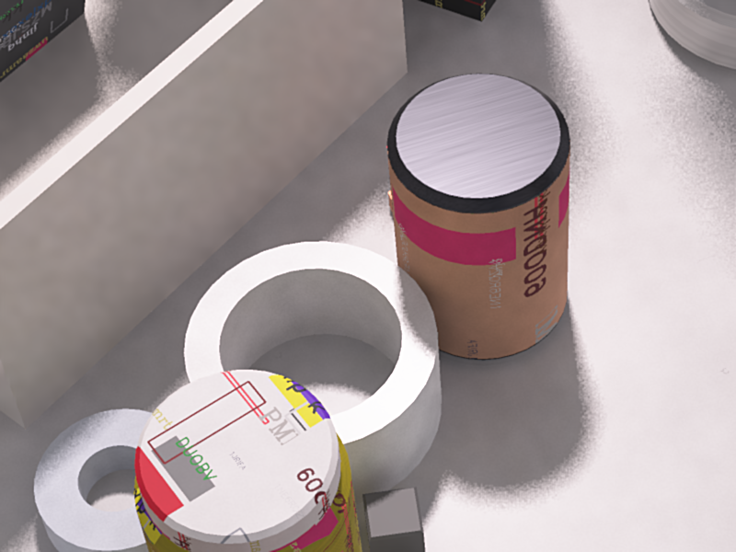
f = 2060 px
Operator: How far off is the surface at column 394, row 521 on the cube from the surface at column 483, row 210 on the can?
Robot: Measured point to point, the surface at column 483, row 210 on the can and the surface at column 394, row 521 on the cube are 5.1 in apart.
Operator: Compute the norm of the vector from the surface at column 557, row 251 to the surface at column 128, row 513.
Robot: From the surface at column 557, row 251 to the surface at column 128, row 513 it is 8.2 in.
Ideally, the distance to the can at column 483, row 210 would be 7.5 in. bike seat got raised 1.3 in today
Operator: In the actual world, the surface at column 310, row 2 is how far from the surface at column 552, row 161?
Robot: Measured in 3D, the distance from the surface at column 310, row 2 to the surface at column 552, row 161 is 5.8 in.
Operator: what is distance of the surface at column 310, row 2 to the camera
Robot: The distance between the lens and the surface at column 310, row 2 is 35.3 in.
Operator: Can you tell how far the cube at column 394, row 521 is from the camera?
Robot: The cube at column 394, row 521 sits 32.4 in from the camera.
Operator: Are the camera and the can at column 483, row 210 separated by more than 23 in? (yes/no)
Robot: Yes
